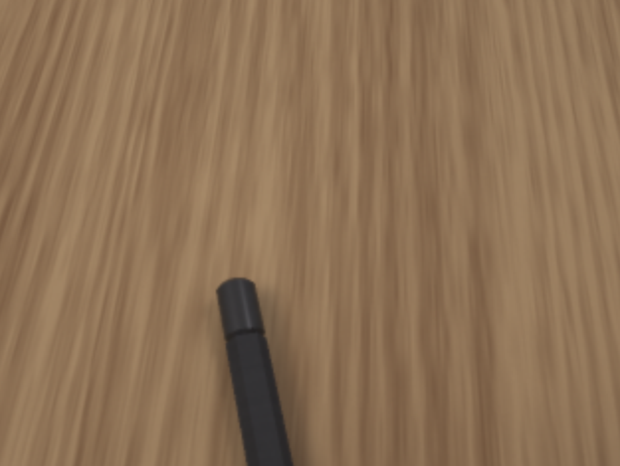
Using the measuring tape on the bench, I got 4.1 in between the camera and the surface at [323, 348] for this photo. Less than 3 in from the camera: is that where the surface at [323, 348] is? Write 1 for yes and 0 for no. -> 0
